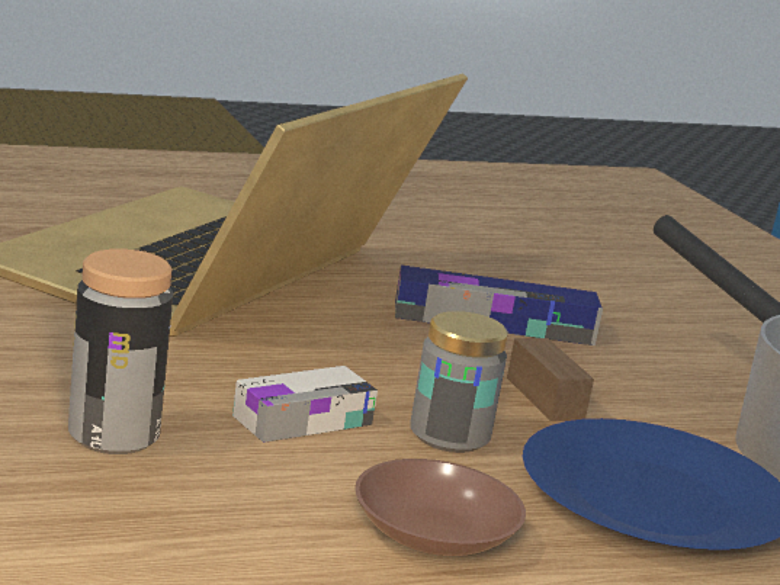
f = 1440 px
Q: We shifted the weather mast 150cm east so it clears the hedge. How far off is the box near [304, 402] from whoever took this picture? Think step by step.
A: True size: about 11.1 cm
Edges: (232, 413), (376, 394)
Size in the image = sqrt((376 - 232)^2 + (413 - 394)^2) = 145 px
Distance = focal length * true size / size in the image = 1440 * 11.1 / 145 = 110.2 cm
